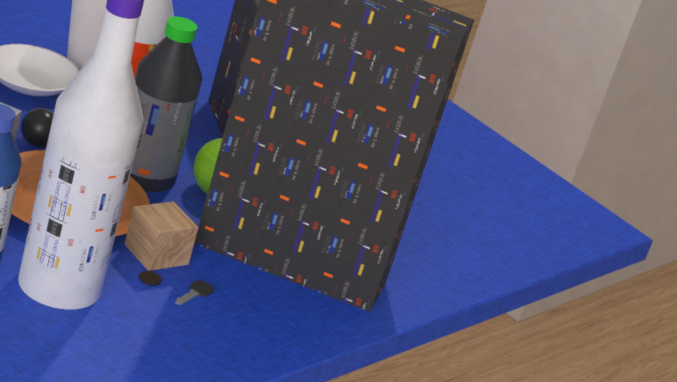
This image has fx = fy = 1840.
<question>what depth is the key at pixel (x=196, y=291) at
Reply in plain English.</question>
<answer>The key at pixel (x=196, y=291) has a depth from the camera of 1.74m.</answer>
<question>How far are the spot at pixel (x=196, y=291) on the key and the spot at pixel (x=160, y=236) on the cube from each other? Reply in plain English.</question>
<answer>Going straight from the spot at pixel (x=196, y=291) on the key to the spot at pixel (x=160, y=236) on the cube covers 0.06m.</answer>
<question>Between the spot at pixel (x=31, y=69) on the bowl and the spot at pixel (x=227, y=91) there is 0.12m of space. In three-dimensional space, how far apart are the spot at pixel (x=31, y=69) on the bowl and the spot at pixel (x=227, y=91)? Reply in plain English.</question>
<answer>In the real scene, the spot at pixel (x=31, y=69) on the bowl and the spot at pixel (x=227, y=91) are separated by 0.12m, point to point.</answer>
